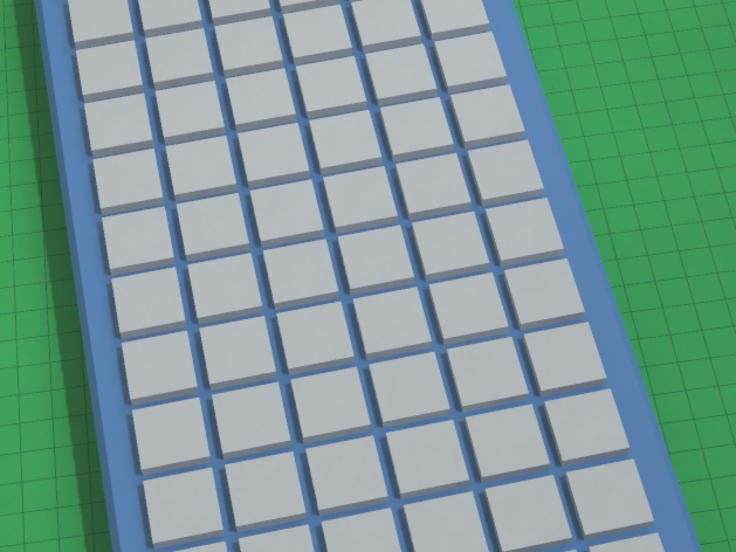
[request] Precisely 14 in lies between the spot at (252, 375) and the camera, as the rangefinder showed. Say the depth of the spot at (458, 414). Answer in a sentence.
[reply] The camera is 13.9 in from the spot at (458, 414).
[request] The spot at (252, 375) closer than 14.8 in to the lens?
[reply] Yes
